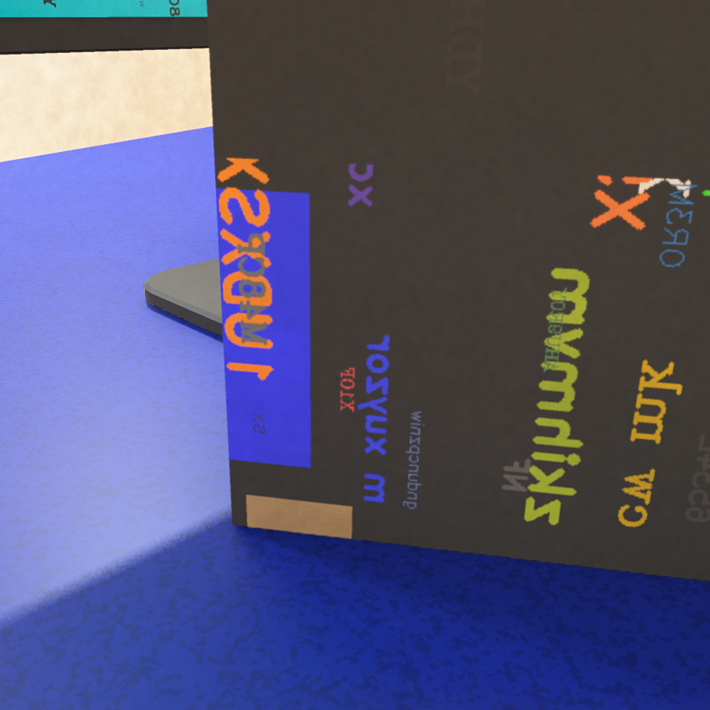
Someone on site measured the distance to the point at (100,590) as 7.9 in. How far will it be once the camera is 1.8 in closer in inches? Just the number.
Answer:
6.1
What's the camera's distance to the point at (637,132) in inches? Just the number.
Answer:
6.7
